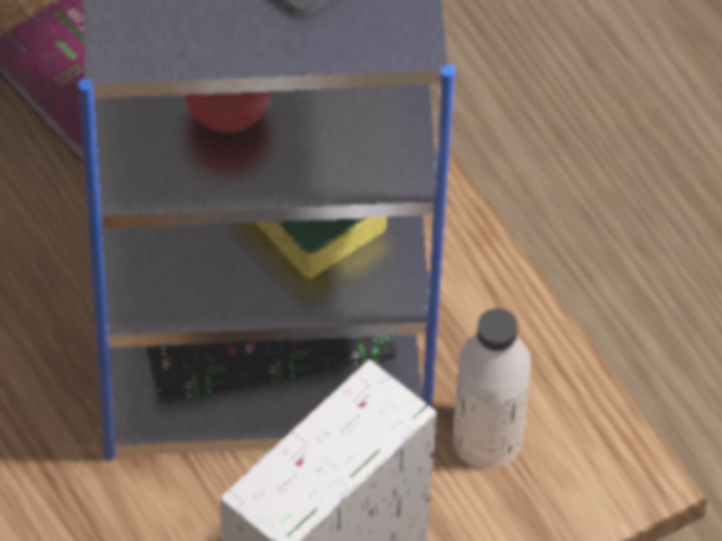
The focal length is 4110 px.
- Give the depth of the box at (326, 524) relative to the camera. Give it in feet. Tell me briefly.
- It's roughly 9.5 ft from the lens.
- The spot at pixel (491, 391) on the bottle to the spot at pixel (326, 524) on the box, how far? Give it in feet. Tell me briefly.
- ~0.7 ft
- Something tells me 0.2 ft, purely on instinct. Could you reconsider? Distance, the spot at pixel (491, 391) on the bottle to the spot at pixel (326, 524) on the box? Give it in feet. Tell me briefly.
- 0.7 ft or so.
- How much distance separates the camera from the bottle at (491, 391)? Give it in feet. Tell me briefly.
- Depth: 10 ft.
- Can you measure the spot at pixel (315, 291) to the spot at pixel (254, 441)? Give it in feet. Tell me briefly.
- Roughly 0.6 ft in a straight line.
